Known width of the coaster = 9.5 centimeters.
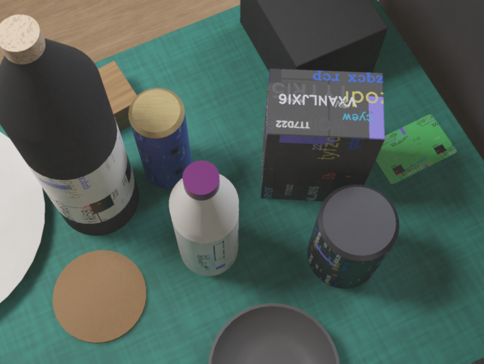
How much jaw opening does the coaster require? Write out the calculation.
True span = 9.5 cm (your figure)
No estimate is needed, so the answer is 9.5 cm.
